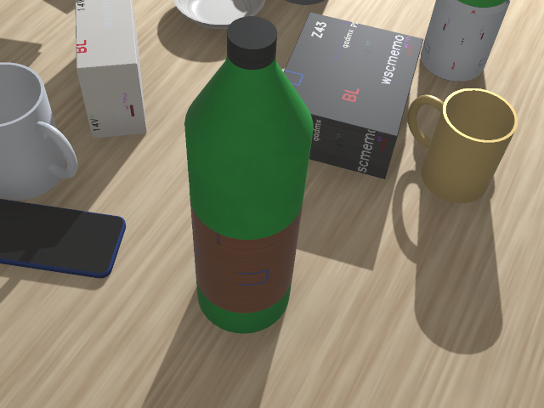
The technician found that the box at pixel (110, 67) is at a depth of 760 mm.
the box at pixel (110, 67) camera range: 760 mm
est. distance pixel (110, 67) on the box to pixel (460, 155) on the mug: 393 mm
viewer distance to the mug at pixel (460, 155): 752 mm
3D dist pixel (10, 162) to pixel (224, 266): 286 mm
